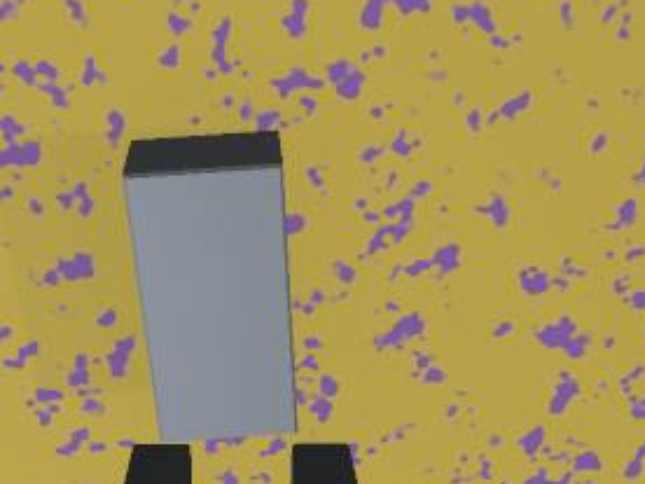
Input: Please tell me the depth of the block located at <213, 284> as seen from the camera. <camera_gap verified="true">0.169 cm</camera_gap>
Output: That 0.169 cm doesn't fit this picture. I'd estimate 0.169 metres.
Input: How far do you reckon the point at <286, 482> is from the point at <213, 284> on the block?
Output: 0.073 metres.
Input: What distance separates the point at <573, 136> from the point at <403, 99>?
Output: 0.037 metres.
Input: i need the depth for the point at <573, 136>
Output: 0.181 metres.
